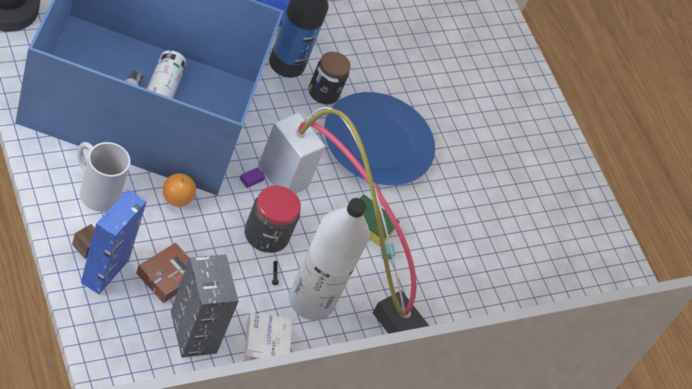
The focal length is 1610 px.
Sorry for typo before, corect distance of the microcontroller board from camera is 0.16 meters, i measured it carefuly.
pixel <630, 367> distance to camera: 3.33 meters
